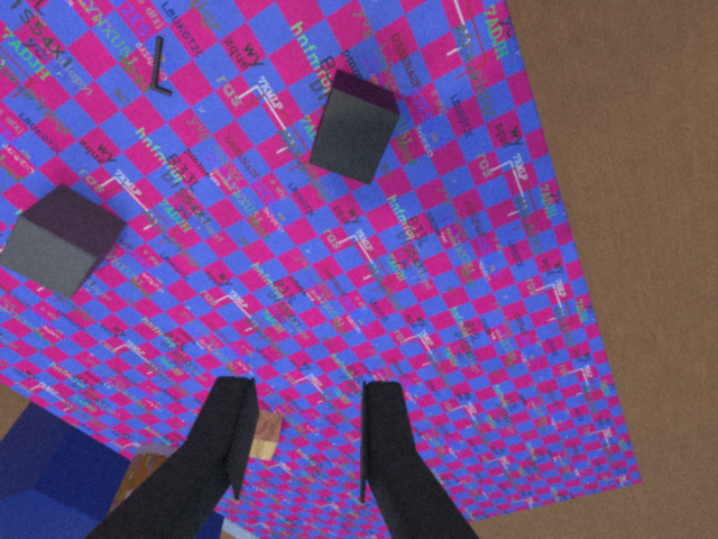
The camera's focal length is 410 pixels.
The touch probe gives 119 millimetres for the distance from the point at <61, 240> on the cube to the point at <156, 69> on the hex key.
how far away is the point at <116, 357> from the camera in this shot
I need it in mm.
The depth is 382 millimetres.
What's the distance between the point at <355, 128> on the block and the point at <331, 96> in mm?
I get 20 millimetres.
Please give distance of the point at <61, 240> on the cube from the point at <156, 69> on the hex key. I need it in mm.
From what you told me, 119 millimetres.
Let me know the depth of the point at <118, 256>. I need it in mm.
315 millimetres.
